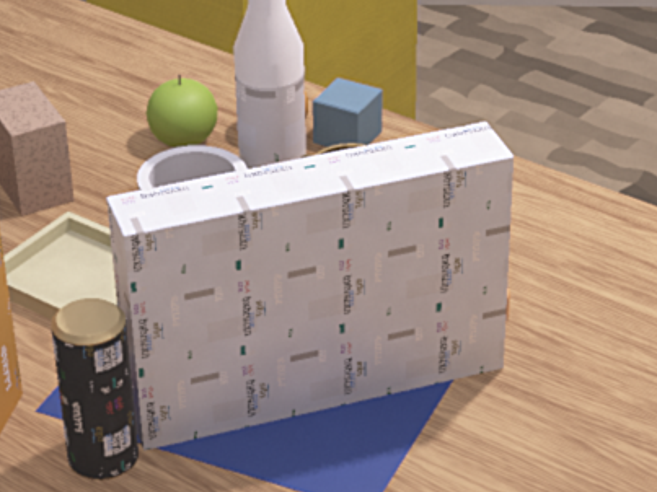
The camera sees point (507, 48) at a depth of 3.83 meters.
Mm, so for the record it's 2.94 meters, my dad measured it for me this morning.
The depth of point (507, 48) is 2.94 meters.
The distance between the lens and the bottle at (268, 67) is 1.24 meters.
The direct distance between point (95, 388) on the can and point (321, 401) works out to 0.15 meters.
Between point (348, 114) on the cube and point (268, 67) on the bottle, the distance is 0.11 meters.
